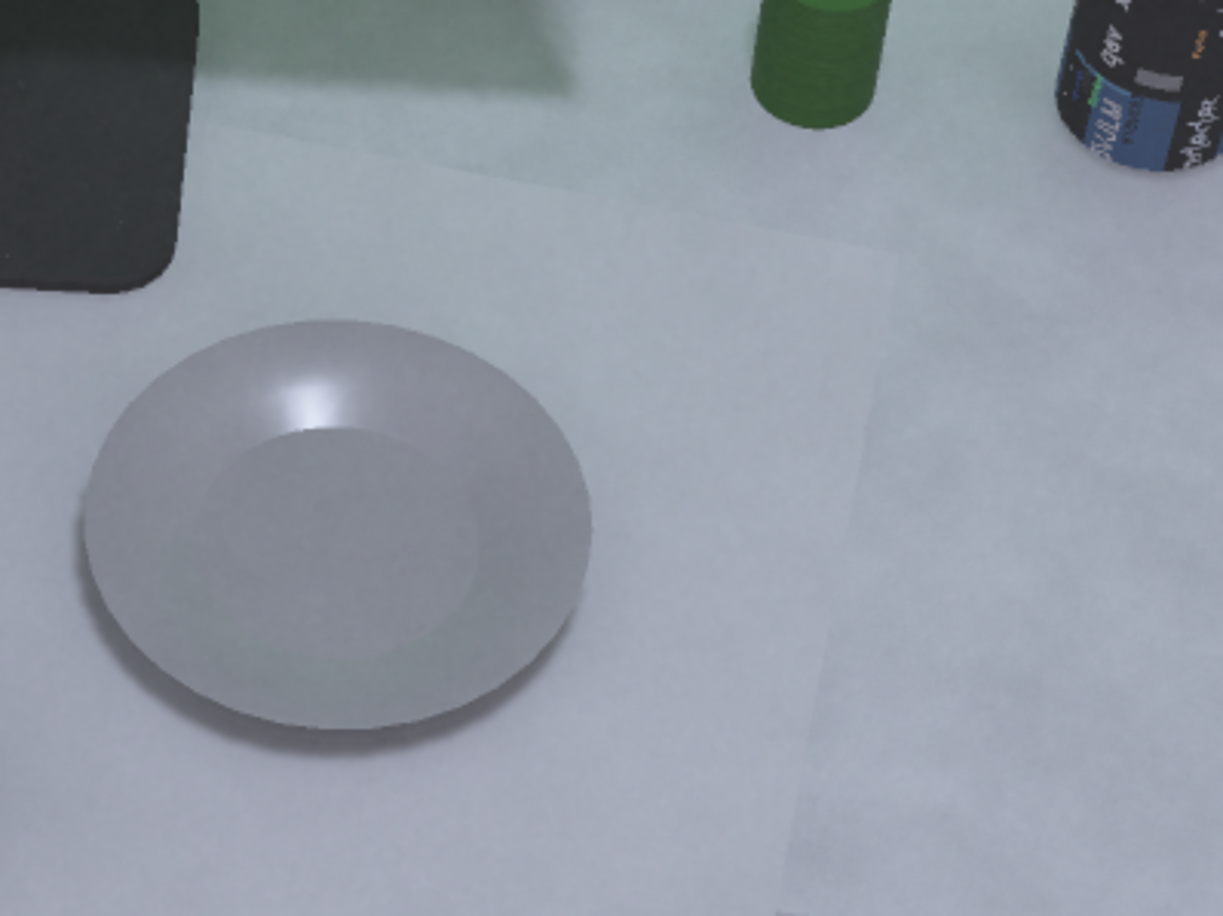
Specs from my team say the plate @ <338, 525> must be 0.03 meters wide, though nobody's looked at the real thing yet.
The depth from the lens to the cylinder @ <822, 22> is 1.61 meters.
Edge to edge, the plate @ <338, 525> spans 0.18 meters.
